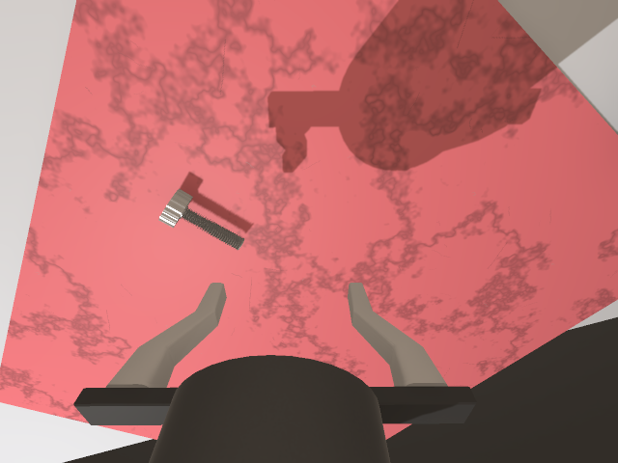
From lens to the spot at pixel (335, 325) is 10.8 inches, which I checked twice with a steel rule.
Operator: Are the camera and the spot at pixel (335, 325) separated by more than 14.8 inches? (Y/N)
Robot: N
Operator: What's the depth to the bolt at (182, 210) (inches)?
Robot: 7.2 inches
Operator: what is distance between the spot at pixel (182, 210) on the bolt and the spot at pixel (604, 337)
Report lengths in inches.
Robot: 91.7 inches
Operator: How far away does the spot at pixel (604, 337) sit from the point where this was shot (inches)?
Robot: 64.5 inches
